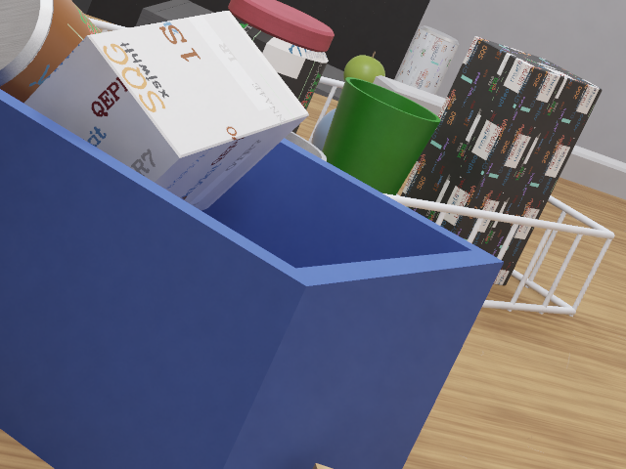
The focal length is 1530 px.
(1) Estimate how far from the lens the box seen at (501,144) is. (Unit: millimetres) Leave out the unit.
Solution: 1136
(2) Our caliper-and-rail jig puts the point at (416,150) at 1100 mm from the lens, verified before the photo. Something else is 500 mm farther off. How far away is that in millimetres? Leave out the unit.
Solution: 1600
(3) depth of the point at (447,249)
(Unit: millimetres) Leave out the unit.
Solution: 722
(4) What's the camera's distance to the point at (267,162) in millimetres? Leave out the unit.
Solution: 766
